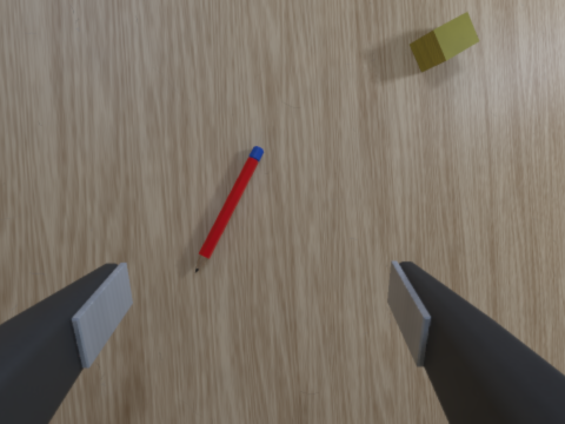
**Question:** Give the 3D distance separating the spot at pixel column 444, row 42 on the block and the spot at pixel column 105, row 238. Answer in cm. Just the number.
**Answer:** 29.9

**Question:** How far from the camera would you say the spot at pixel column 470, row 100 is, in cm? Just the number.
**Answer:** 36.6

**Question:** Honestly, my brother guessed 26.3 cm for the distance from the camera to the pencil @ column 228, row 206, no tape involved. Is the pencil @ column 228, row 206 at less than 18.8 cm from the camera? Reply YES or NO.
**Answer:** NO.

